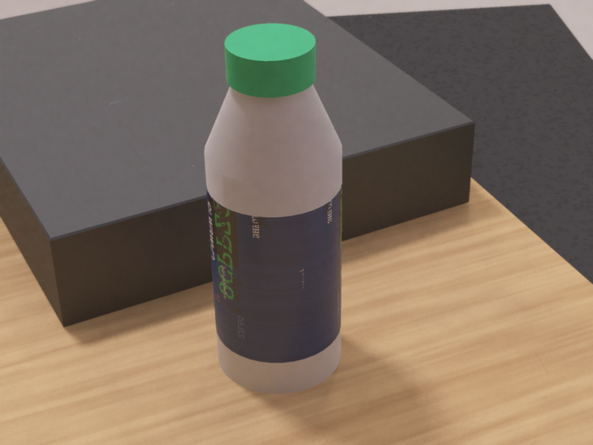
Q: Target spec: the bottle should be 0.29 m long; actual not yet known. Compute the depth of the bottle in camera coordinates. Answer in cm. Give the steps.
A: Physical size ≈ 13.7 cm
Endpoints: (273, 23), (273, 393)
Size in pixels = 393 - 23 = 370 px
Focal length ≈ 1150 px
Depth = focal length · physical size / size in pixels = 1150 · 13.7 / 370 = 42.6 cm
